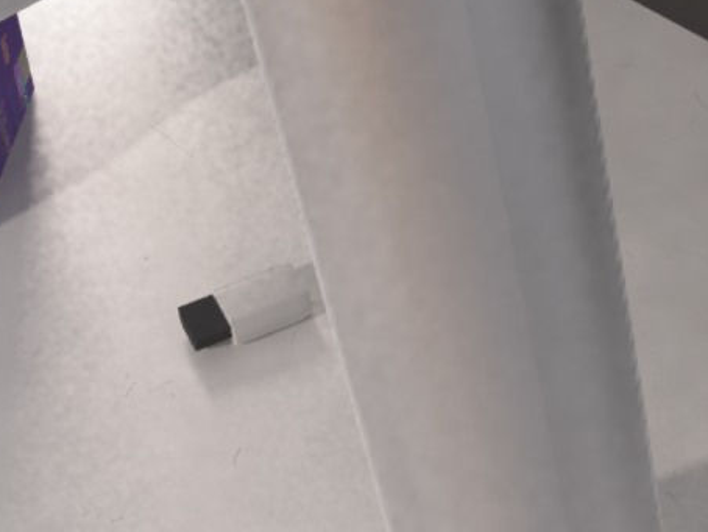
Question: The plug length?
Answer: About 59 mm

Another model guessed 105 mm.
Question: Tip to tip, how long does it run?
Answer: About 59 mm

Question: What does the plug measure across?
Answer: About 29 mm

